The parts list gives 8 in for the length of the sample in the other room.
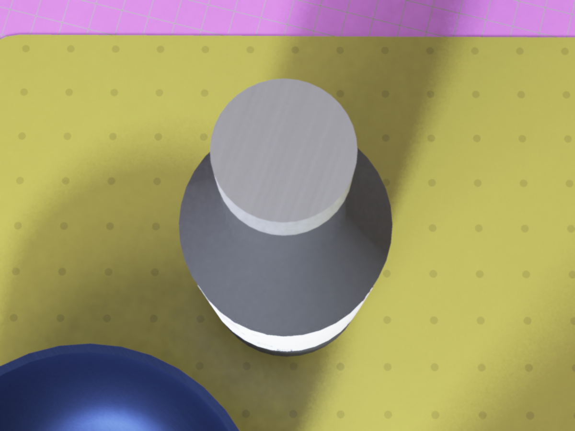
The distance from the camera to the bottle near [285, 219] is 9 in.
